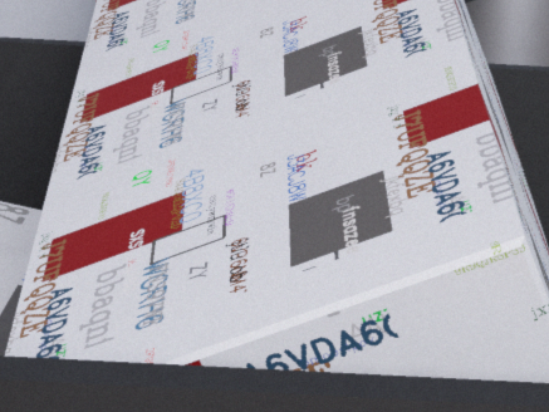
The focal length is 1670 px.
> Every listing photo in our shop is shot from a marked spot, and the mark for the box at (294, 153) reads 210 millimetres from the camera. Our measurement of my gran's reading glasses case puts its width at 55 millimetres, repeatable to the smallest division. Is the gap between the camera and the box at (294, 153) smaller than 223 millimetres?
yes
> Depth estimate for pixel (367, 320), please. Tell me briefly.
Depth: 174 millimetres.
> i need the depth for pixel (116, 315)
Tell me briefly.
191 millimetres from the camera.
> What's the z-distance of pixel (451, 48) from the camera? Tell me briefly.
Depth: 220 millimetres.
